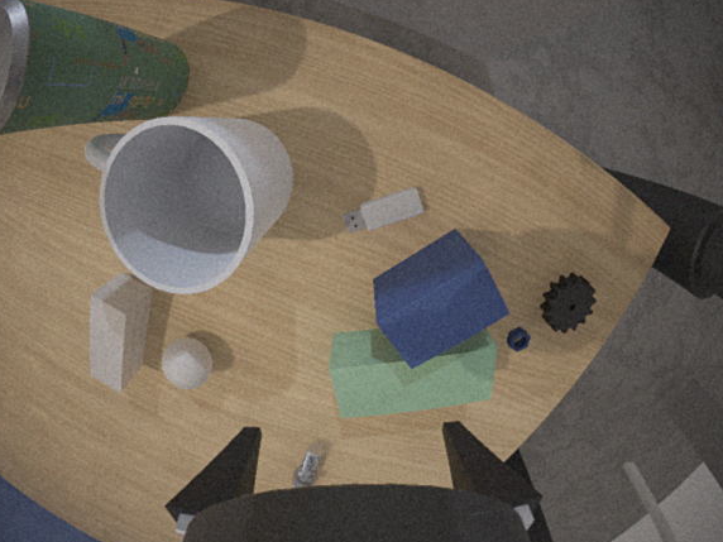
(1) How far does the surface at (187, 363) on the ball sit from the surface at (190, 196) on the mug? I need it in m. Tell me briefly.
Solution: Roughly 0.115 m.
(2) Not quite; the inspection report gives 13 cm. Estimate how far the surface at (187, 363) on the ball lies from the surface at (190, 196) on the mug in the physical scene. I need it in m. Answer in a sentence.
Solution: It comes to 0.13 m.
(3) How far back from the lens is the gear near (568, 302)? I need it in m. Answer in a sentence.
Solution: That's 0.254 m.
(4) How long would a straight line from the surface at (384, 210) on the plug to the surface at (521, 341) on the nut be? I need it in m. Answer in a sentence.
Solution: I get 0.168 m.
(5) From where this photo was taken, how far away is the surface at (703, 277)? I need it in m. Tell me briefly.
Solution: 0.231 m from the camera.
